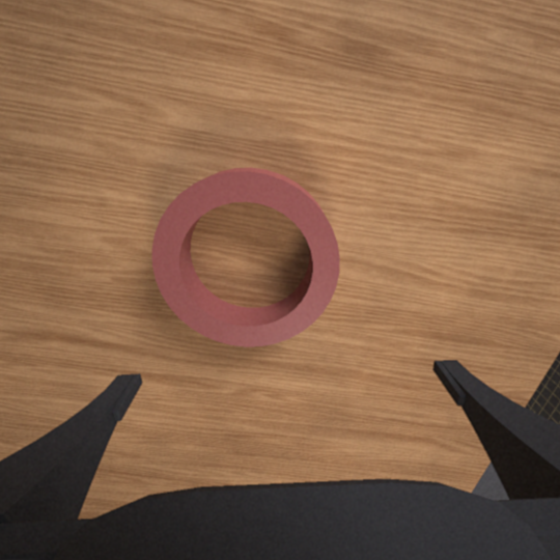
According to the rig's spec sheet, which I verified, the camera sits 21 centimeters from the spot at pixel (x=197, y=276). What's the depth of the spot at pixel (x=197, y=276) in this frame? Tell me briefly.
The spot at pixel (x=197, y=276) has a depth from the camera of 21 centimeters.
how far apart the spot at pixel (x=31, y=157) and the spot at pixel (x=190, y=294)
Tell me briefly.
Between the spot at pixel (x=31, y=157) and the spot at pixel (x=190, y=294), the distance is 11.7 centimeters.
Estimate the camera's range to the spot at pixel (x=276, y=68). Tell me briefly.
The camera sees the spot at pixel (x=276, y=68) at a depth of 16.4 centimeters.
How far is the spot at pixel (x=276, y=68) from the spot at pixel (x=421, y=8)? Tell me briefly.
The spot at pixel (x=276, y=68) and the spot at pixel (x=421, y=8) are 7.5 centimeters apart.
